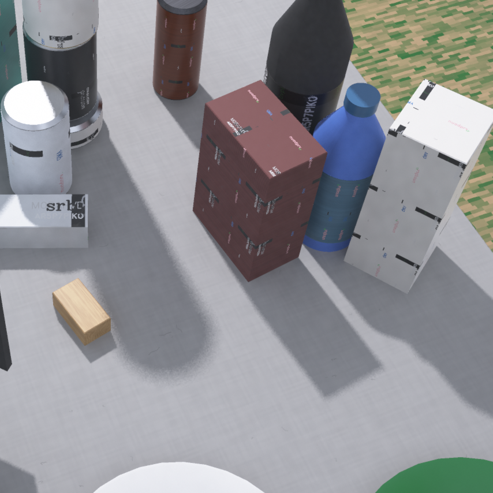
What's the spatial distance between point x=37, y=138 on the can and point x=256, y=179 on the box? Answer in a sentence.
It comes to 217 mm.
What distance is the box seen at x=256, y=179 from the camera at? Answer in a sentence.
That's 864 mm.
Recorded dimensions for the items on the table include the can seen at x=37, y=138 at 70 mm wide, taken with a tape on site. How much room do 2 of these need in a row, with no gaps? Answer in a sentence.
Going by the figure you gave, it's 140 mm.
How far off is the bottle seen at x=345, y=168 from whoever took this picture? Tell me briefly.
978 mm from the camera.
